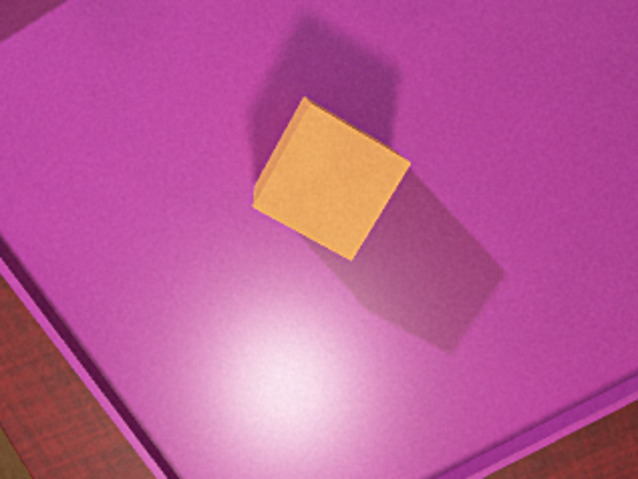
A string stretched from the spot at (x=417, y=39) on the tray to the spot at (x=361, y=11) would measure 23 mm.
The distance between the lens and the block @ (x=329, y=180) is 242 mm.
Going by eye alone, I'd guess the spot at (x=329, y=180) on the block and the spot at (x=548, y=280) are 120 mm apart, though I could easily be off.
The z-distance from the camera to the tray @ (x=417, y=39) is 271 mm.
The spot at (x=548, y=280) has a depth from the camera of 299 mm.
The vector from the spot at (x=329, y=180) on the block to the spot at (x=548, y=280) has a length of 116 mm.
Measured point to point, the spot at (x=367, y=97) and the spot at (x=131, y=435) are 168 mm apart.
